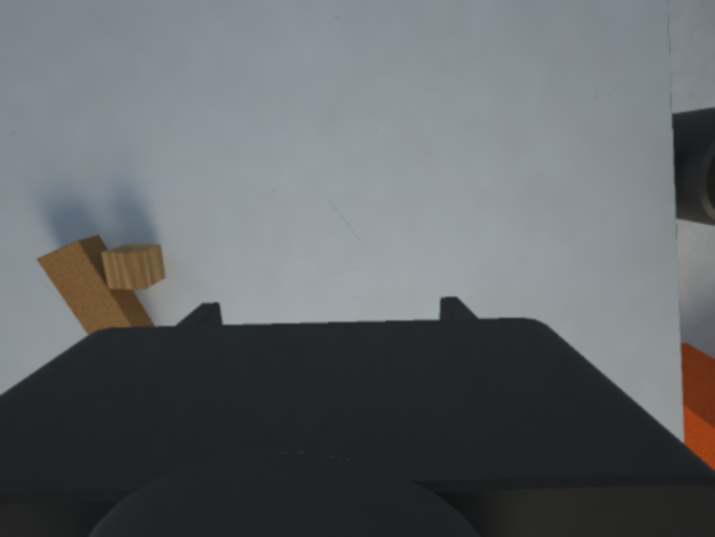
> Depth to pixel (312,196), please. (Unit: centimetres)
Roughly 28 cm.
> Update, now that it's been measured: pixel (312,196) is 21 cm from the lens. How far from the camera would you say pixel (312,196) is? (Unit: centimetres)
That's 21 cm.
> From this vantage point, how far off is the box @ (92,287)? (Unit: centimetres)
Depth: 21 cm.
